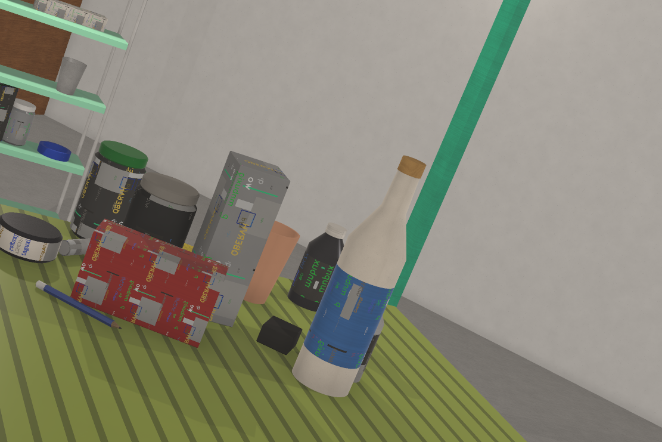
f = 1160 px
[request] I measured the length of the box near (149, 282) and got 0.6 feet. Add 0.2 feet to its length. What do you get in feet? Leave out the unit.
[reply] 0.8
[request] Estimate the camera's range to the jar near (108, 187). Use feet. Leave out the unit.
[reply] 5.8
